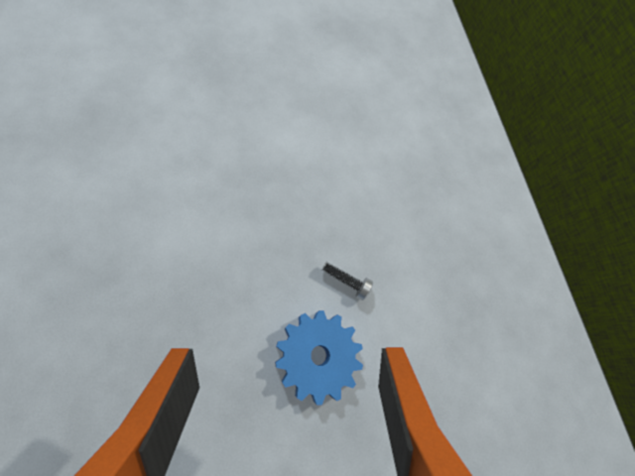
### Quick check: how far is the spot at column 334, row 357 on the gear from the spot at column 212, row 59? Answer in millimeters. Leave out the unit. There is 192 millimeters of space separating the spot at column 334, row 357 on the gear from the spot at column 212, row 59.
192

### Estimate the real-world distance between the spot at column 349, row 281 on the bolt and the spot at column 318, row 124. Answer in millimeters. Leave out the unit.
101

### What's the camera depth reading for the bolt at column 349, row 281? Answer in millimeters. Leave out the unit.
168

